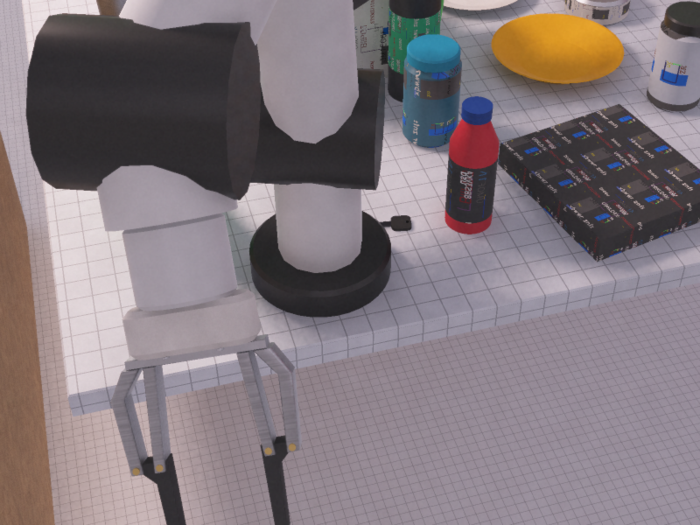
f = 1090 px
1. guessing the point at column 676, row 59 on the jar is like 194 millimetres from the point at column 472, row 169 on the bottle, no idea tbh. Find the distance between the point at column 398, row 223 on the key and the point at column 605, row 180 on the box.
224 millimetres
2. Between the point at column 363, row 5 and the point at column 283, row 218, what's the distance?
373 millimetres
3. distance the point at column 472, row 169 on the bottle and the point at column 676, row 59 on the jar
329 millimetres
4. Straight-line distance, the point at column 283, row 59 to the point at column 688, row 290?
1401 millimetres
